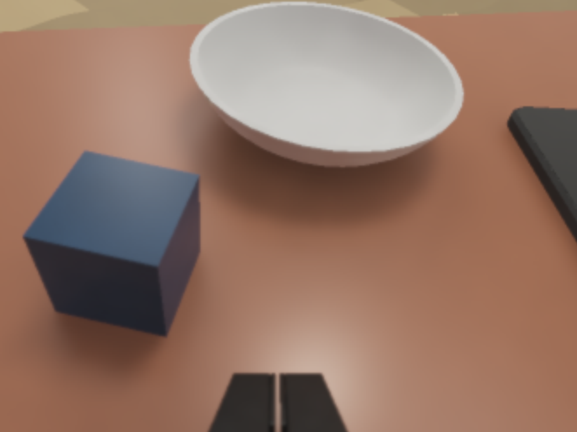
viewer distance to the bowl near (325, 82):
0.24 m.
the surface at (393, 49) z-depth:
0.24 m.
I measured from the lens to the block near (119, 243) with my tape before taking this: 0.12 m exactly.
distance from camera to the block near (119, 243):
0.12 m.
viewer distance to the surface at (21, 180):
0.18 m.
